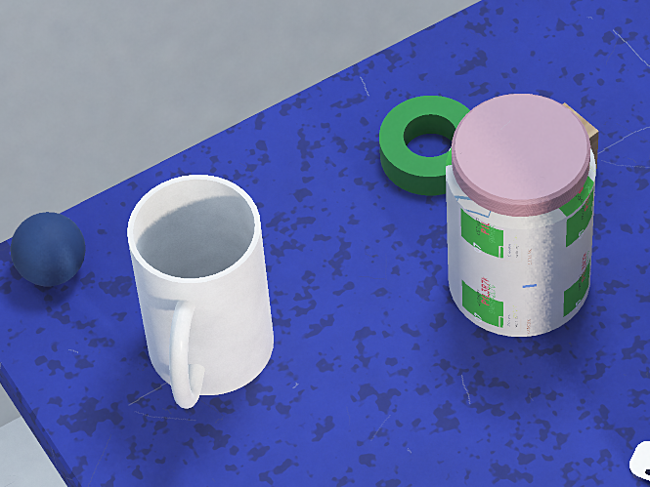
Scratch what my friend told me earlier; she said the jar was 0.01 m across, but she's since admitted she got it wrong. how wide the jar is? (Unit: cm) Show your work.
Depth ≈ 152.5 cm
Endpoints: (447, 215), (592, 215)
Size in the image = 592 − 447 = 145 px
Focal length ≈ 2790 px
Physical size = depth × size in the image ÷ focal length = 152.5 × 145 ÷ 2790 = 7.9 cm
